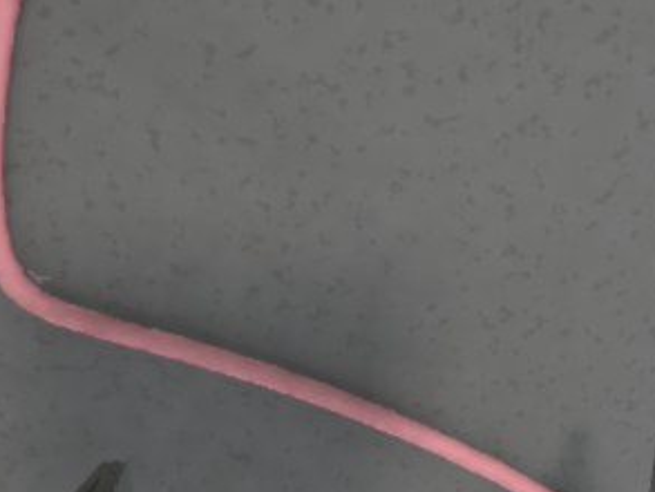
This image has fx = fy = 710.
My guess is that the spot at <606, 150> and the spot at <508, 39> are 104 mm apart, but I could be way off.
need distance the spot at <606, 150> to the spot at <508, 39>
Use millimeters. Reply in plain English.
Estimated: 24 mm.
